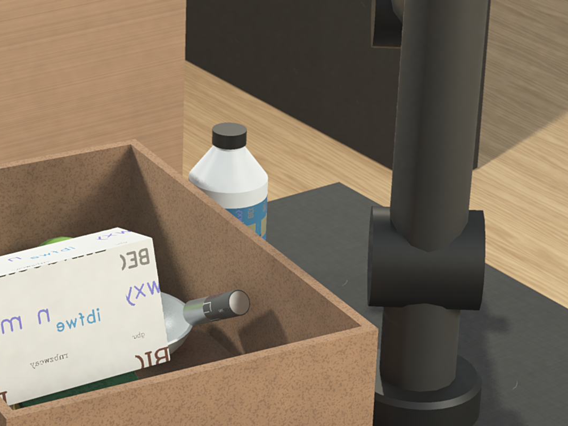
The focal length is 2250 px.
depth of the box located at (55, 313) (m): 1.7
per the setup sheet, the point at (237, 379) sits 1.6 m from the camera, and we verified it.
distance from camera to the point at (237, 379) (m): 1.6
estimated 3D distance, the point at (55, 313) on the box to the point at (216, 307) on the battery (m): 0.15
